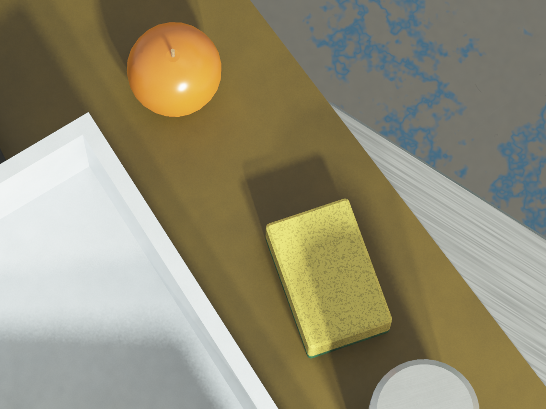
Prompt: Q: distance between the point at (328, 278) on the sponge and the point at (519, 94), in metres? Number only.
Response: 0.81

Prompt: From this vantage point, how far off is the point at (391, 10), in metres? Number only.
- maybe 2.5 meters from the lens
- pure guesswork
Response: 2.41

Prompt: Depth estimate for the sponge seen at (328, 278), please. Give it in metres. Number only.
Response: 1.62

